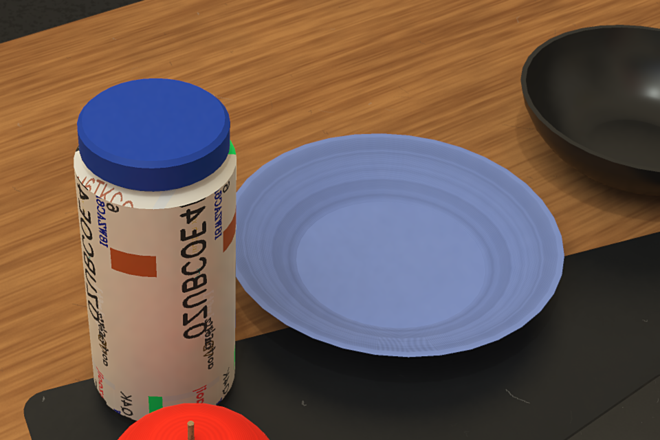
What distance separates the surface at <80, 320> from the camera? 64.1 cm
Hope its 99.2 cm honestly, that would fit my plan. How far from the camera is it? 64.1 cm
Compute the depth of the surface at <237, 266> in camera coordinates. 64.3 cm
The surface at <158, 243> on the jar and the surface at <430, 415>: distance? 16.7 cm
